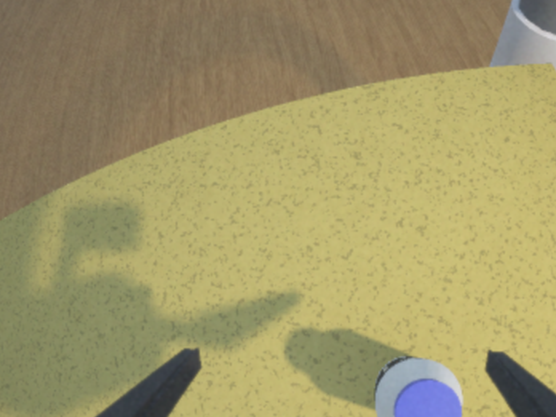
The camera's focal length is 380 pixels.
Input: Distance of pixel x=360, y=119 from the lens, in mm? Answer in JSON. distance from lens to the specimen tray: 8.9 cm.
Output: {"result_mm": 331}
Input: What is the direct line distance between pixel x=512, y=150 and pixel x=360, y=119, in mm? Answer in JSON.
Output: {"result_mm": 139}
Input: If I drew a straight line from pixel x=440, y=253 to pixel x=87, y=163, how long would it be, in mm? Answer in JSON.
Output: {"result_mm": 1745}
